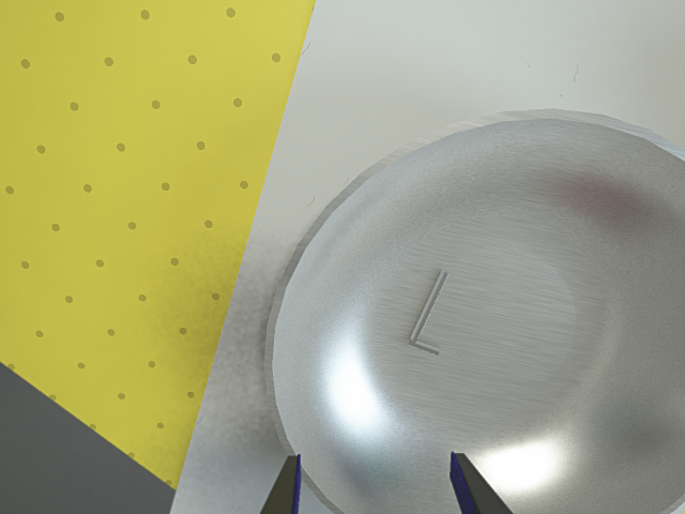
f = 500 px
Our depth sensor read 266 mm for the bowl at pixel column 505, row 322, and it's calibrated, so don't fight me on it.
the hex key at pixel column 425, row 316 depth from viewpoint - 261 mm
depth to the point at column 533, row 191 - 238 mm
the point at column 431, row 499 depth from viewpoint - 271 mm
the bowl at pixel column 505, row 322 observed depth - 266 mm
